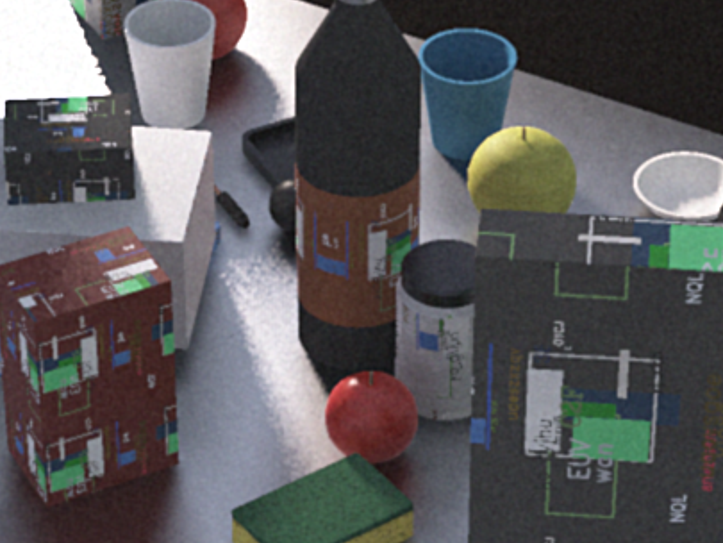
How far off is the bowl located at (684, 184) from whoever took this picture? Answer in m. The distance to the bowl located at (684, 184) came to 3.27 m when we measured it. It's 3.27 m.
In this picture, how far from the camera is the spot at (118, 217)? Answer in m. That's 3.02 m.
